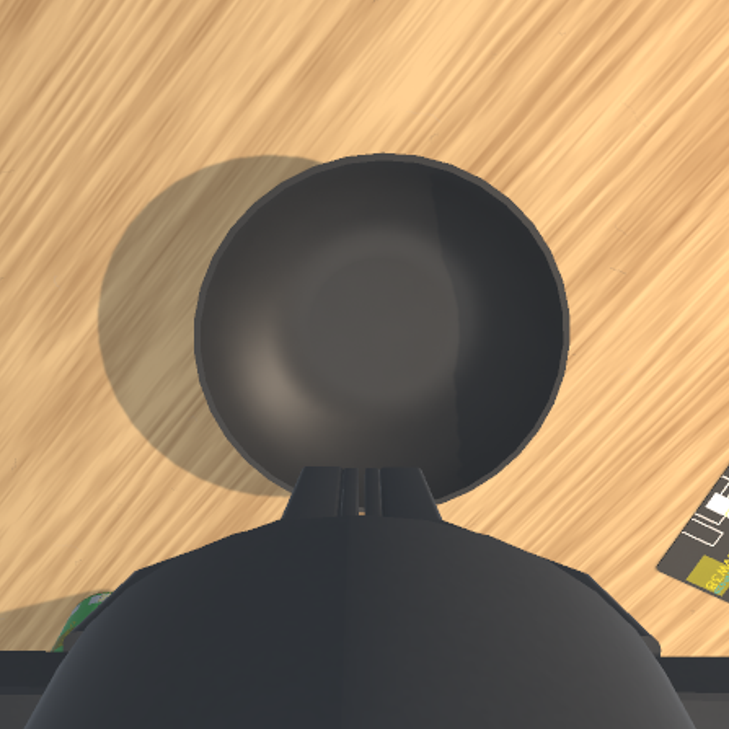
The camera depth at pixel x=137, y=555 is 397 millimeters.
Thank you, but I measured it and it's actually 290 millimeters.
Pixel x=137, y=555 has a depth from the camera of 290 millimeters.
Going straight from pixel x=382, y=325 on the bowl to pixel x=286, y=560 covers 223 millimeters.
